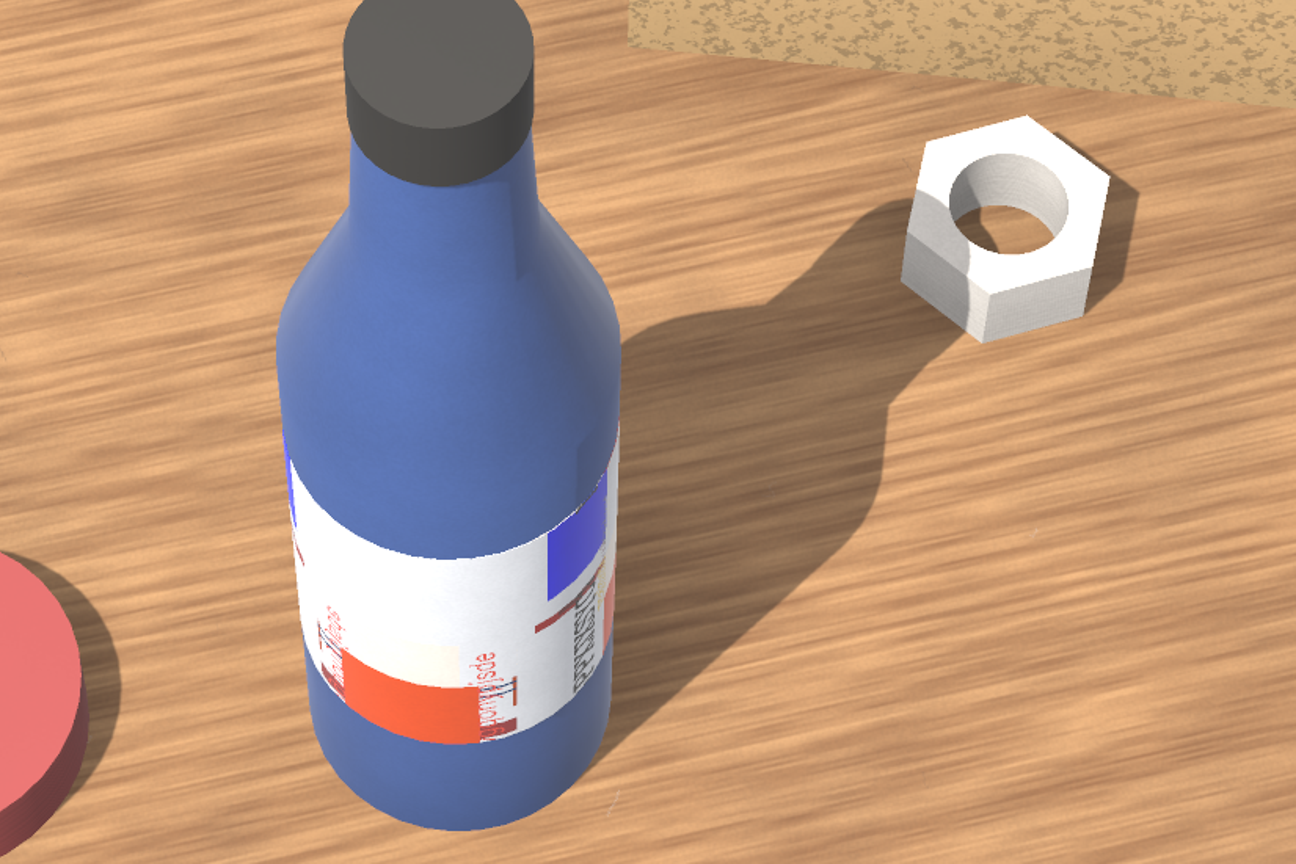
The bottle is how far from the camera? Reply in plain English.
About 79 centimeters from the camera.

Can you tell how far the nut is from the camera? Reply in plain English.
Depth: 98.2 centimeters.

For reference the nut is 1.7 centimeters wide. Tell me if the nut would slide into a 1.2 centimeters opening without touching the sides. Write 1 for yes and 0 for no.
0

